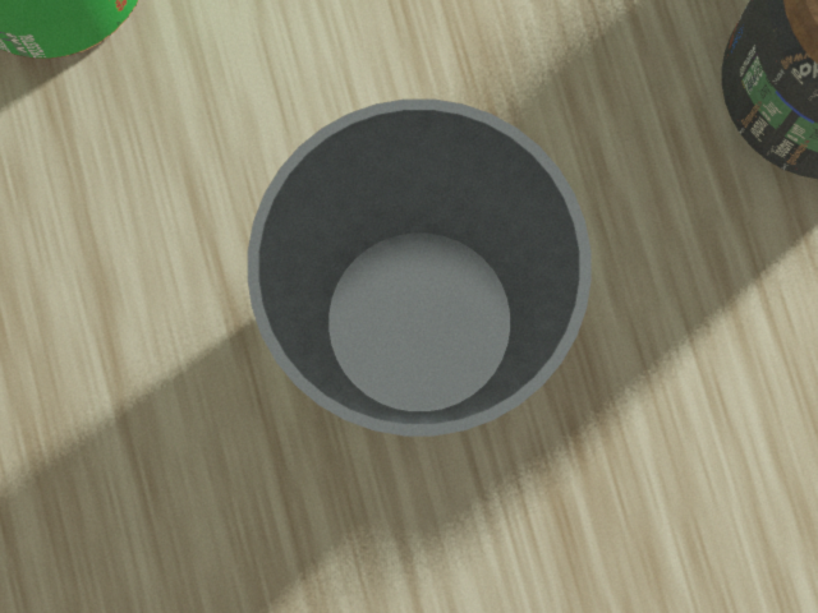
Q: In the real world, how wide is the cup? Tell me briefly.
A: Approximately 90 millimeters.
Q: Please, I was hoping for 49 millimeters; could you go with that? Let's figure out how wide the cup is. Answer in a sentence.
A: That'd be about 90 millimeters.
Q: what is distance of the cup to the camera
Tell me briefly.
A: Estimated at 533 millimeters.
